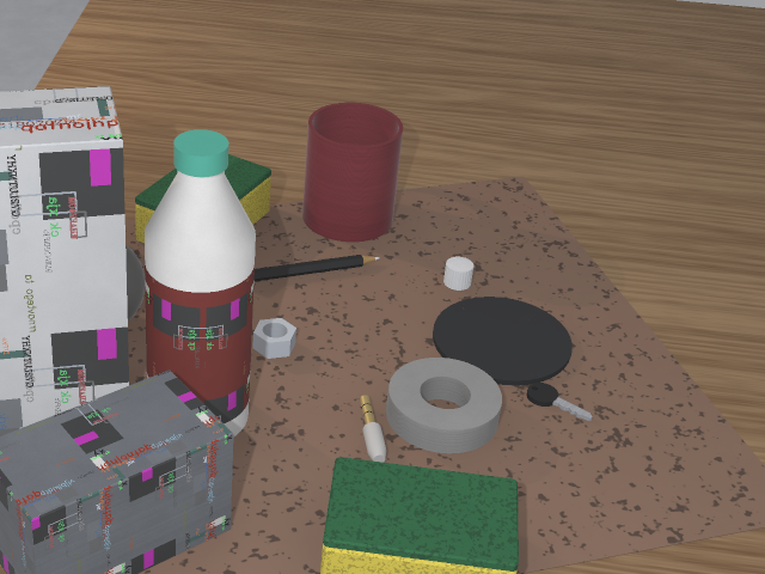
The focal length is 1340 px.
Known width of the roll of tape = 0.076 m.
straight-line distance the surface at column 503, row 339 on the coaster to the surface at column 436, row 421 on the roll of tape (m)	0.134
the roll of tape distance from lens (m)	0.898
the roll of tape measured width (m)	0.076
